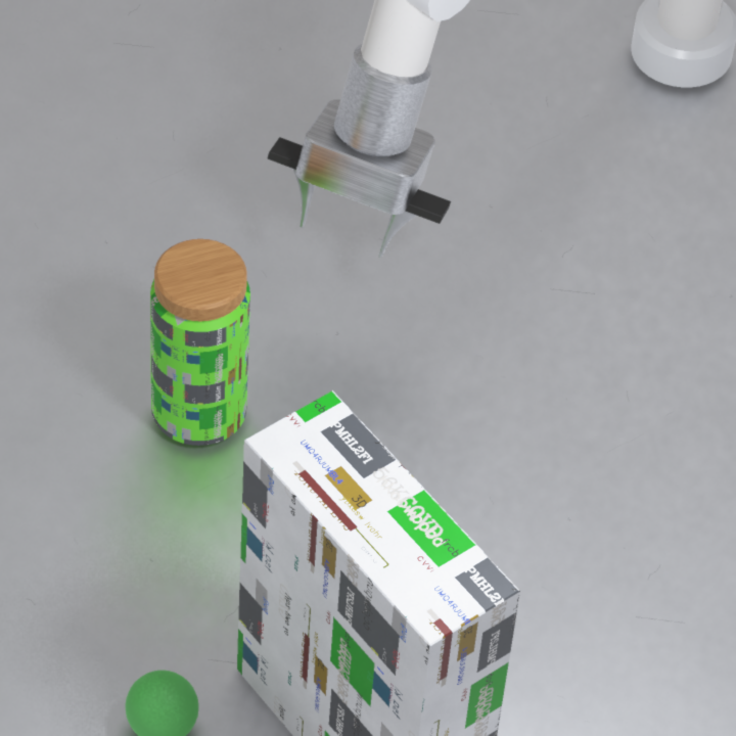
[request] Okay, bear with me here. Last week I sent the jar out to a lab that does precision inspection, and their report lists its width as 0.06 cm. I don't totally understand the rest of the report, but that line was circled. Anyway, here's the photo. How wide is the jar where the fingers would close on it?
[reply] About 0.06 m, going by the photo. Is 0.06 cm a typo?
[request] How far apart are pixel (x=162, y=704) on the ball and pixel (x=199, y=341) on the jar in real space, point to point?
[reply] roughly 0.22 m
